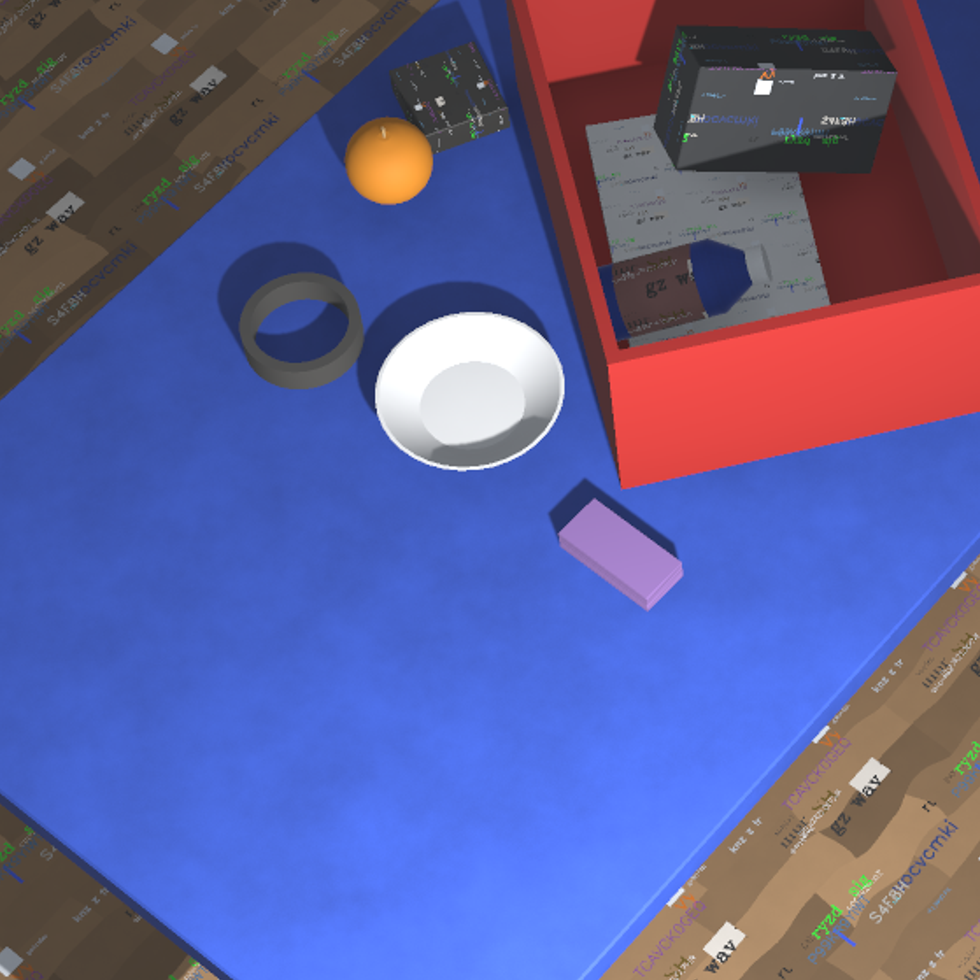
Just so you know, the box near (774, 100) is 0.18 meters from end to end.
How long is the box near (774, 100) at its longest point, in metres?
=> 0.18 meters
